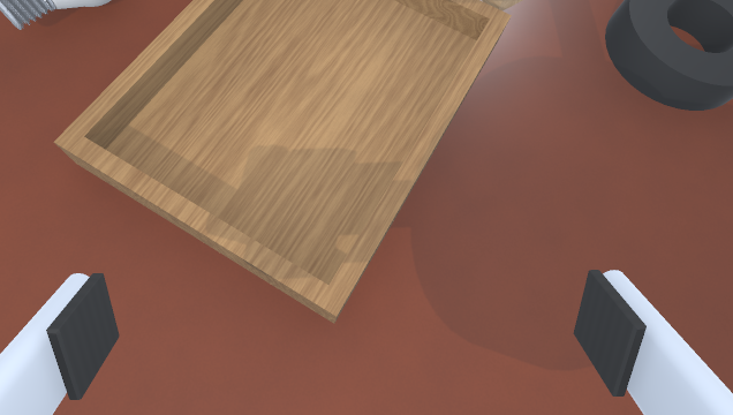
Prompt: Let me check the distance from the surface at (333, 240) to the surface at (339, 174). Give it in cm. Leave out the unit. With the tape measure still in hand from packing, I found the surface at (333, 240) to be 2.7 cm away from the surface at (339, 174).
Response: 2.7

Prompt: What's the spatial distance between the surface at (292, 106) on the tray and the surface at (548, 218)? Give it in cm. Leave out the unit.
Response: 11.3

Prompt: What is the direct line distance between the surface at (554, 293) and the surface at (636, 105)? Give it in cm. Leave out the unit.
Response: 10

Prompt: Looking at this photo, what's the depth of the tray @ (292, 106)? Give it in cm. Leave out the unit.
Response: 19.6

